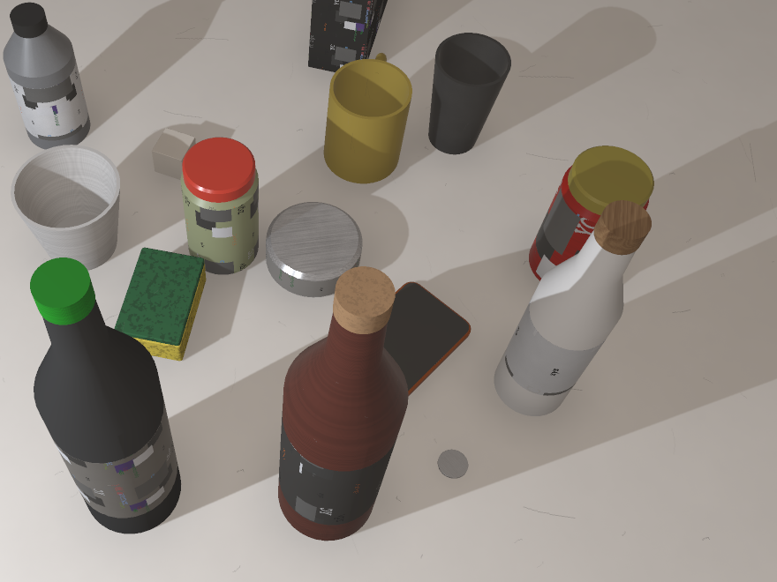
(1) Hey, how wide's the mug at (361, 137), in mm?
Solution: 70 millimeters
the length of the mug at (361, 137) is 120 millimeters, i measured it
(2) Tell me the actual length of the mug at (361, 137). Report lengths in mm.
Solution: 120 millimeters
